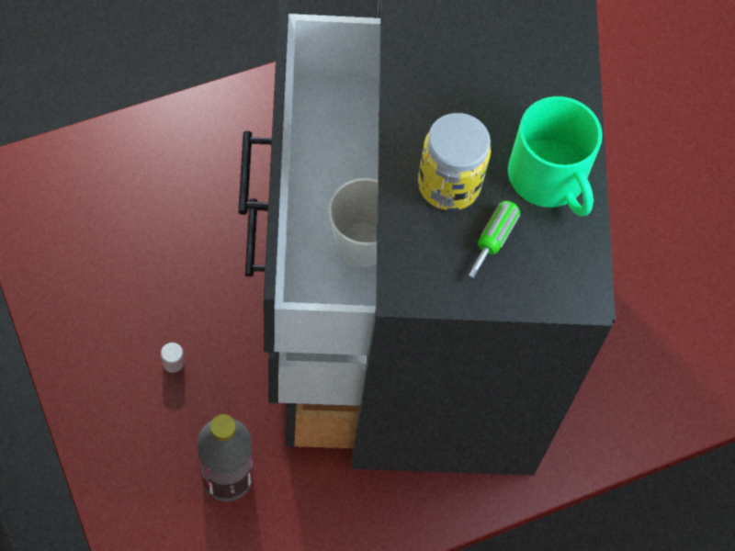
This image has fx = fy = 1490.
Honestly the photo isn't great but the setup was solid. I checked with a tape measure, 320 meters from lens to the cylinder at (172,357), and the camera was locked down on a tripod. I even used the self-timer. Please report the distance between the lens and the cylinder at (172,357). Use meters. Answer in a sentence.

That 320 meters doesn't fit this picture. I'd estimate 2.03 meters.

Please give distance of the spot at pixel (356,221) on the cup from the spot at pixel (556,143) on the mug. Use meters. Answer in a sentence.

That's roughly 0.27 meters.

